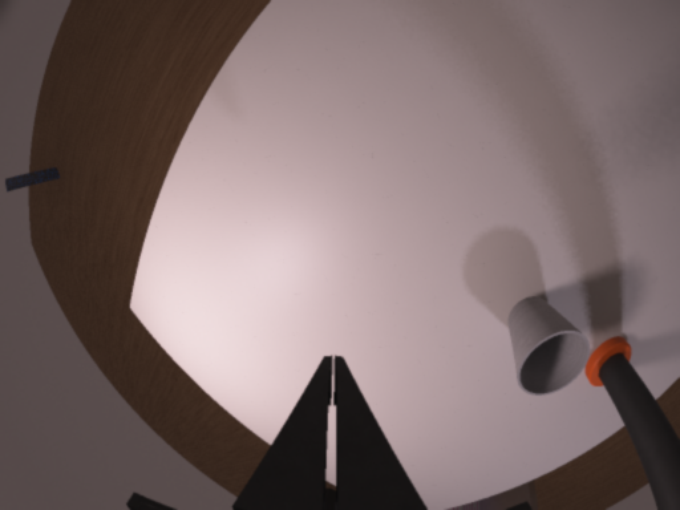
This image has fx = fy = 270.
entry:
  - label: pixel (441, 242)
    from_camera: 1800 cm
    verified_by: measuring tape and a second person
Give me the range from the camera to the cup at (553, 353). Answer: Approx. 24.7 cm.
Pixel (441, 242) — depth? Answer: 1800 cm can't be right. It looks like about 30.1 cm.
